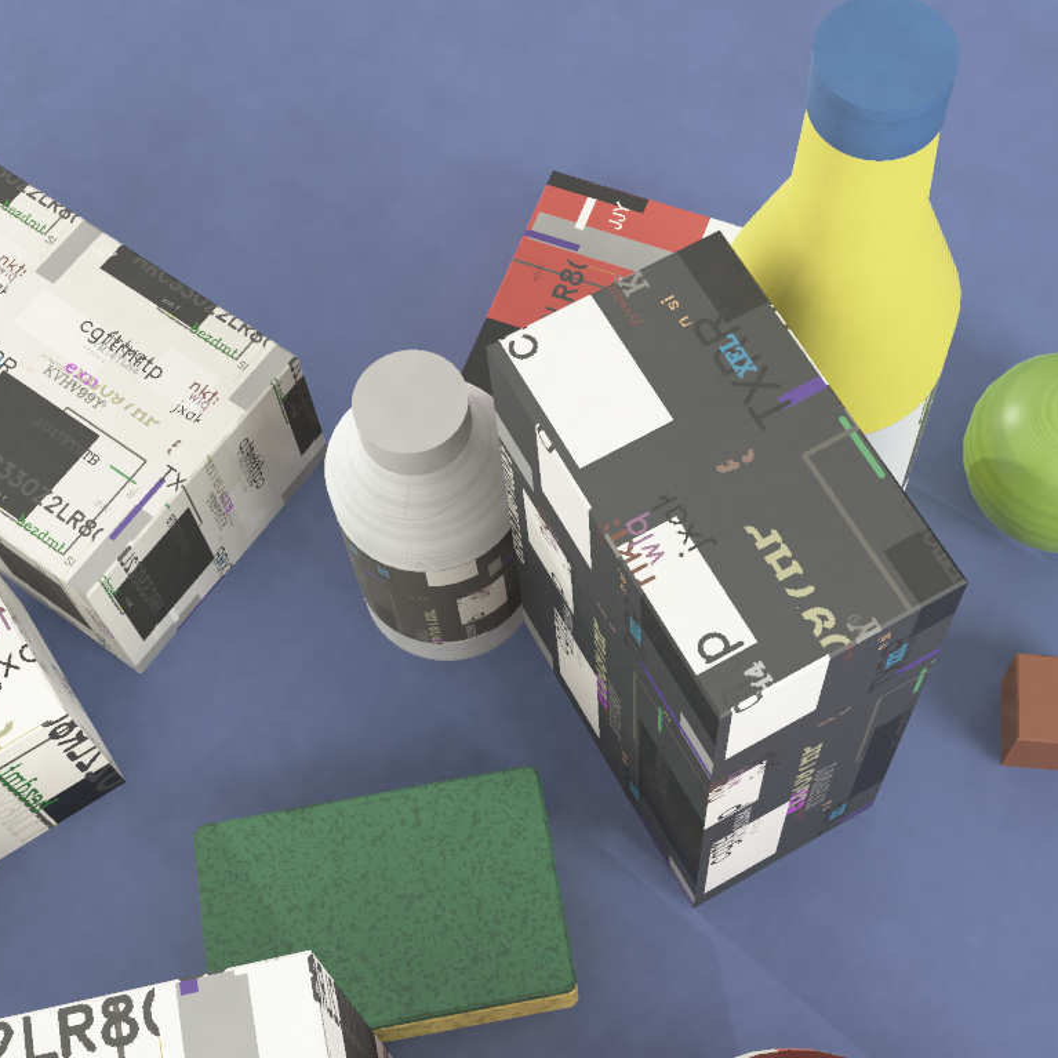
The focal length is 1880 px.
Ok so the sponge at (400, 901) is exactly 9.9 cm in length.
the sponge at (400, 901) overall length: 9.9 cm.
